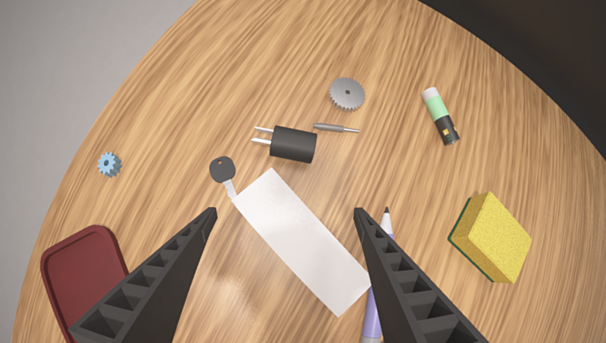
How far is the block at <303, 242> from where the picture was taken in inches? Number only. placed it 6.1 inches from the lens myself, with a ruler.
6.1
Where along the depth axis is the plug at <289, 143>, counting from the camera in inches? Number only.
7.2
